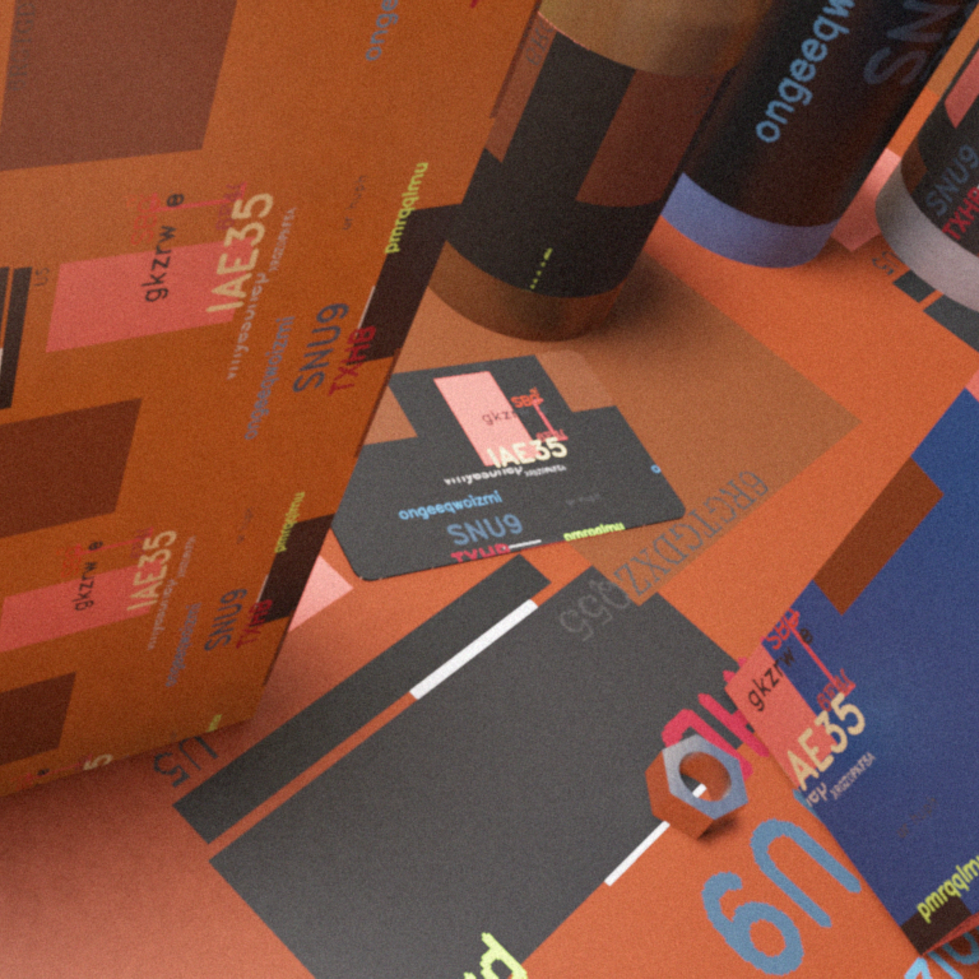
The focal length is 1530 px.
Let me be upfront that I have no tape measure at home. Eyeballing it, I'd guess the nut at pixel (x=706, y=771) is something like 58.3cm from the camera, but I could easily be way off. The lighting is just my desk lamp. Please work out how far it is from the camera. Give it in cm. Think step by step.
Actual span ≈ 1.8 cm
Opposite edges: (653, 760), (737, 812)
Apparent span = √((737 − 653)² + (812 − 760)²) = 99 px
Depth = focal length × actual span / apparent span = 1530 × 1.8 / 99 = 27.8 cm
